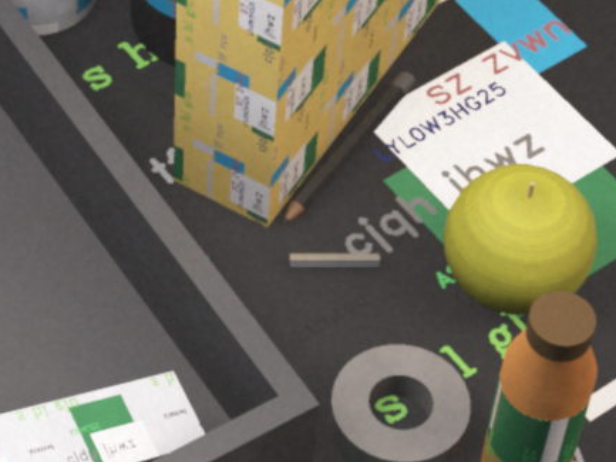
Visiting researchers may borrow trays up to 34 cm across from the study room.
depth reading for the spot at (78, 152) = 115.9 cm
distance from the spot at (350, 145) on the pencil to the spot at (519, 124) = 9.9 cm
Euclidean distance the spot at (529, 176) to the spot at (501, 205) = 2.4 cm
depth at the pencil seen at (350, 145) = 123.1 cm
